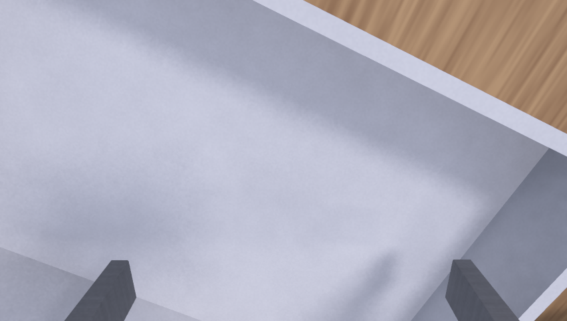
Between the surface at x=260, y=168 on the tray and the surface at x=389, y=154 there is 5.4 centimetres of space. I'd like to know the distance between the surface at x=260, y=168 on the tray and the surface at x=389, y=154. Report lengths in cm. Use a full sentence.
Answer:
Between the surface at x=260, y=168 on the tray and the surface at x=389, y=154, the distance is 5.4 centimetres.
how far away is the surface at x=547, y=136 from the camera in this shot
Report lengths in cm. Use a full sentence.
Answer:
The distance between the lens and the surface at x=547, y=136 is 10.2 centimetres.
